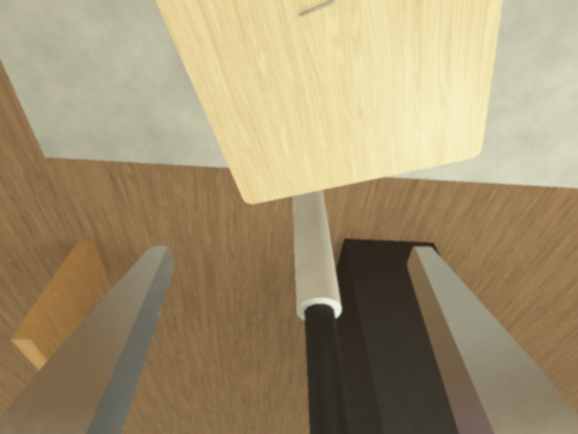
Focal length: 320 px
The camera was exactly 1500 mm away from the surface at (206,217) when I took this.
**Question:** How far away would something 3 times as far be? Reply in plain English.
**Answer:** It works out to 4500 mm.

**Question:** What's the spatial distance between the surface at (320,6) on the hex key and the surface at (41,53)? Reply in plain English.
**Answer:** 327 mm

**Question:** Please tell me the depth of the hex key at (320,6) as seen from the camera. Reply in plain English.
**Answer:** The camera is 338 mm from the hex key at (320,6).

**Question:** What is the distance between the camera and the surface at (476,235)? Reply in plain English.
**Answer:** The camera is 1602 mm from the surface at (476,235).

